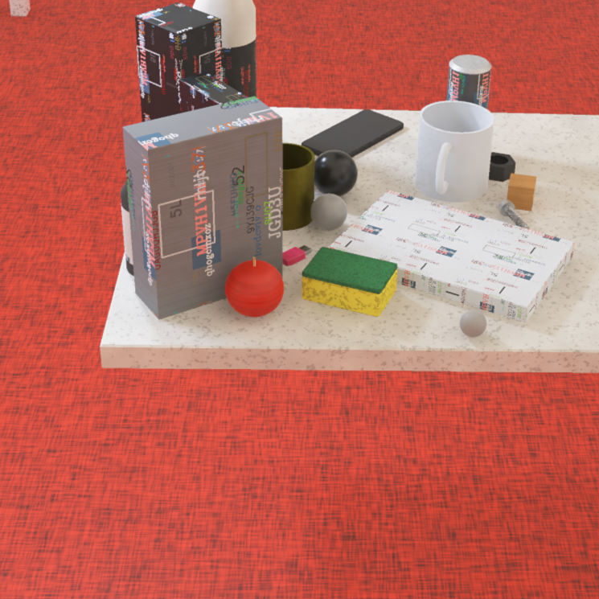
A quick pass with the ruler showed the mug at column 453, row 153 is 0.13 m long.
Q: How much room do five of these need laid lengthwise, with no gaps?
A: 0.65 m
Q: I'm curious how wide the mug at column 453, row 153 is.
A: approximately 0.09 m
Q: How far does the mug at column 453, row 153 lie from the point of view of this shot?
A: approximately 1.49 m
